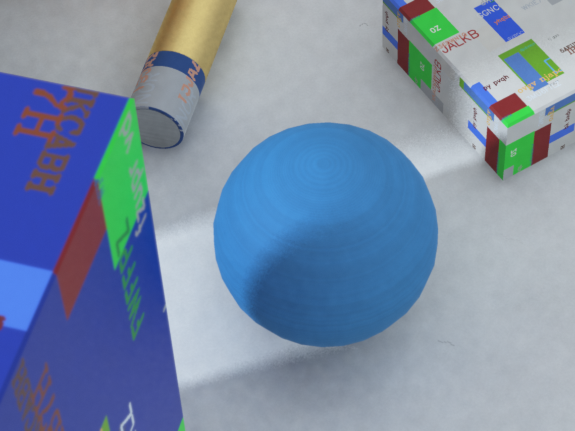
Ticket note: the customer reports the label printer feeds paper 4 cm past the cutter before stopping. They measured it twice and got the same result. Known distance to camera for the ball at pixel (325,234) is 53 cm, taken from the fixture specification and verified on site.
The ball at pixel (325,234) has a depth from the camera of 53 cm.
